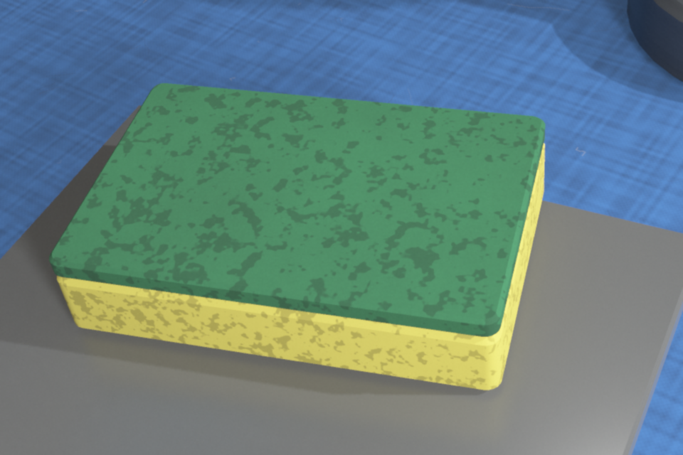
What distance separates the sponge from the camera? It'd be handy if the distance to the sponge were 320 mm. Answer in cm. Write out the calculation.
Physical size: about 11.3 cm
Edges: (90, 188), (528, 256)
Apparent size = sqrt((528 - 90)^2 + (256 - 188)^2) = 443 px
Focal length: about 1150 px
Distance from the camera = focal length * physical size / apparent size = 1150 * 11.3 / 443 = 29.3 cm
